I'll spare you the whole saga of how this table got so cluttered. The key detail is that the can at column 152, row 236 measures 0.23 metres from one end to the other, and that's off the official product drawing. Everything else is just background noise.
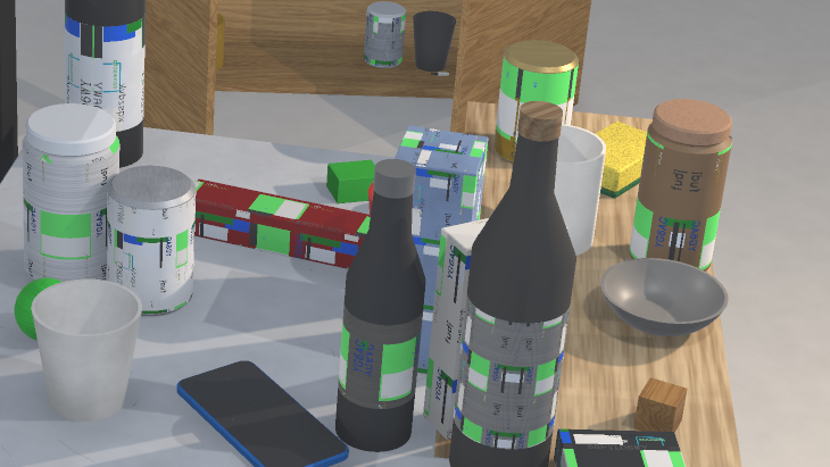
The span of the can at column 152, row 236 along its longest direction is 0.23 metres.
